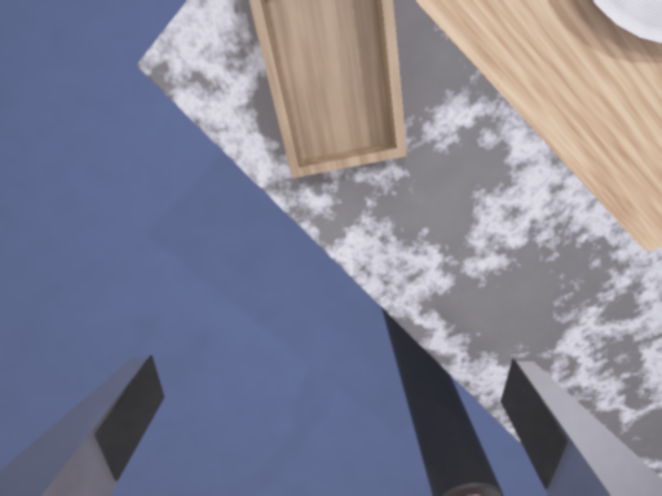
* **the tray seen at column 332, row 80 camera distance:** 24.2 centimetres
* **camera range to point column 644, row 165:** 27.8 centimetres
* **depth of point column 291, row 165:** 24 centimetres
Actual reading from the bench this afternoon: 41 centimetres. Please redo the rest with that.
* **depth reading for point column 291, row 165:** 41 centimetres
